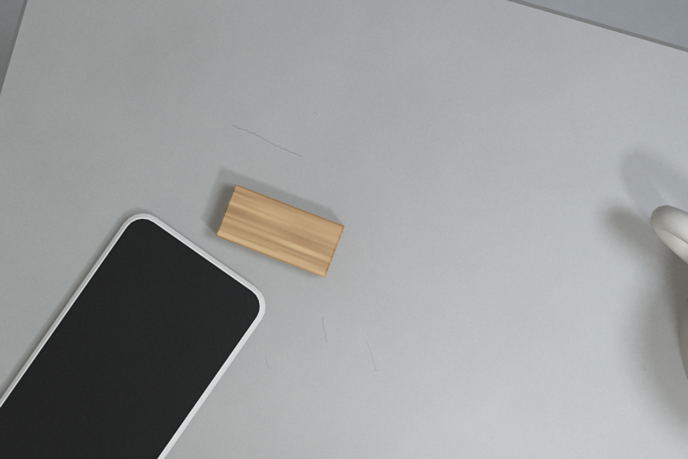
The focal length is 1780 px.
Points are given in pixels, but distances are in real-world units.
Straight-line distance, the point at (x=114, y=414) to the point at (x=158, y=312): 4.5 cm.
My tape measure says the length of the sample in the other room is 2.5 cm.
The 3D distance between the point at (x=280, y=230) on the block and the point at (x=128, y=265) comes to 6.5 cm.
